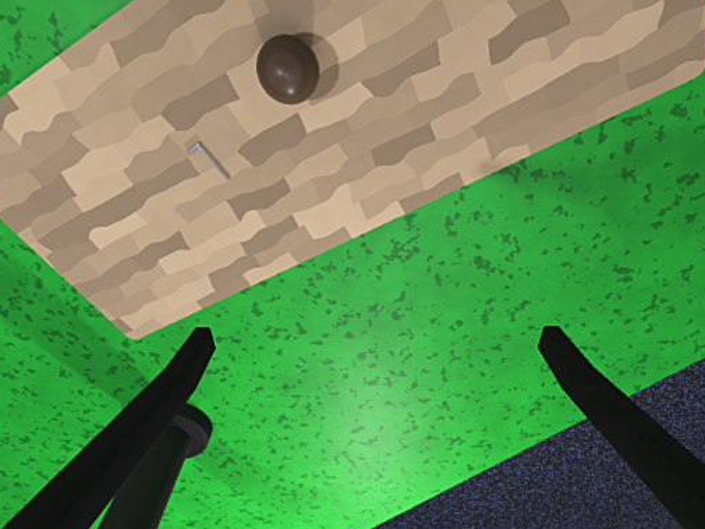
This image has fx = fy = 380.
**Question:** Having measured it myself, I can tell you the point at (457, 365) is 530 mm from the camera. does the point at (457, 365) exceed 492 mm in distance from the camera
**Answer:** Yes

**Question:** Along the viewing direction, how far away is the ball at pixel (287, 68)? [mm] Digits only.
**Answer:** 305

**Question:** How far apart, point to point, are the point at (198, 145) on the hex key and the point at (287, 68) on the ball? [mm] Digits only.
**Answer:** 131

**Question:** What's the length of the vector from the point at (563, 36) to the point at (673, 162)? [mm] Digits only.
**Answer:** 181

